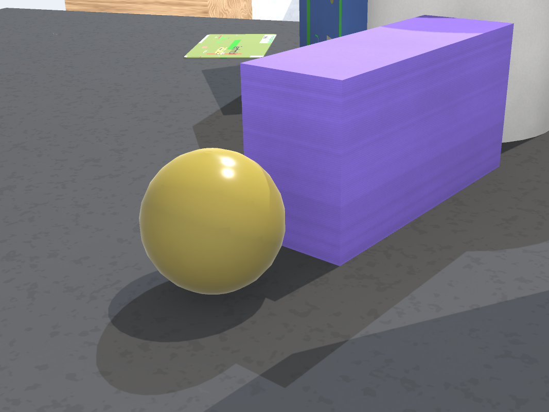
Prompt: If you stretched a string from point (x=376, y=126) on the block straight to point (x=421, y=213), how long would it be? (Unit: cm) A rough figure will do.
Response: 5 centimetres

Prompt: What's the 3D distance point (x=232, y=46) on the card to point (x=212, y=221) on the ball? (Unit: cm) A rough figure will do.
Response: 36 centimetres

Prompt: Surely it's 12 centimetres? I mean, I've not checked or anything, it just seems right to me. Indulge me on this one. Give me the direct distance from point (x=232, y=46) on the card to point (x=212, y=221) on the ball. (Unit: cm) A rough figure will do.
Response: 36 centimetres

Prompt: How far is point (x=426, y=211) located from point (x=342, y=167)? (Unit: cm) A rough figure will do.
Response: 6 centimetres

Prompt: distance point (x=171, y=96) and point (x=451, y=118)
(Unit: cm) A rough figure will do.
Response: 20 centimetres

